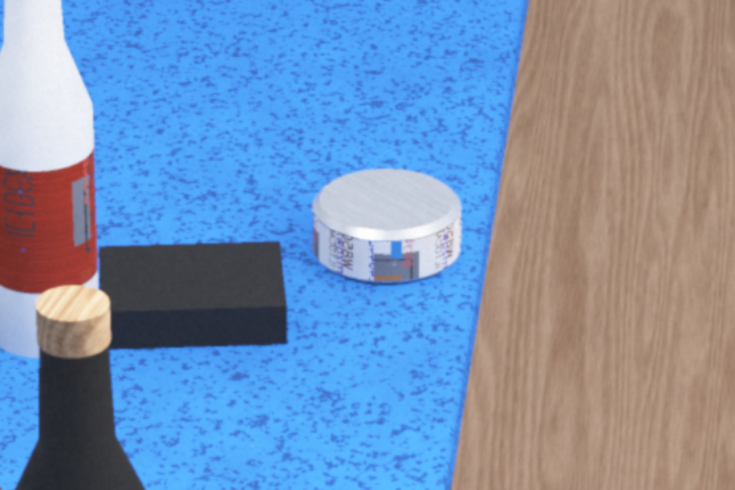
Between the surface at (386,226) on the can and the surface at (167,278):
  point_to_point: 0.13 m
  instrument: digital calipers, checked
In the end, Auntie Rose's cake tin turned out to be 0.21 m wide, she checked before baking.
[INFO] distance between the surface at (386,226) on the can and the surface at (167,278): 0.13 m
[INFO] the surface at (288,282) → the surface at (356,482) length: 0.22 m
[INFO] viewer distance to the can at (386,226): 2.22 m
